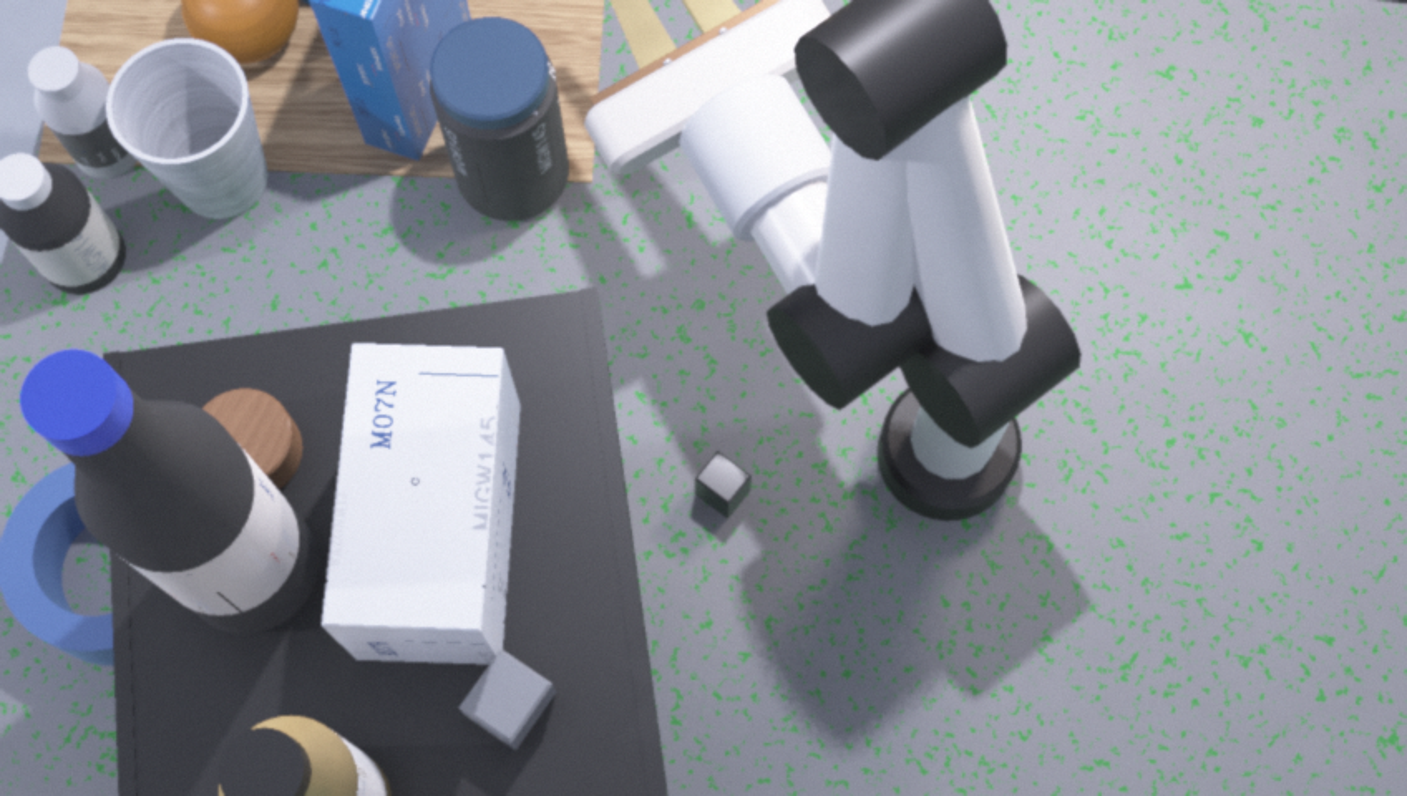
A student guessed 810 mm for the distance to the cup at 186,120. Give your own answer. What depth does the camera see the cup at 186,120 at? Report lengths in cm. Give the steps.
Physical size ≈ 11.0 cm
Edges: (131, 59), (265, 183)
Size in the image = sqrt((265 - 131)^2 + (183 - 59)^2) = 183 px
Focal length ≈ 1720 px
Depth = focal length * physical size / size in the image = 1720 * 11.0 / 183 = 103.4 cm
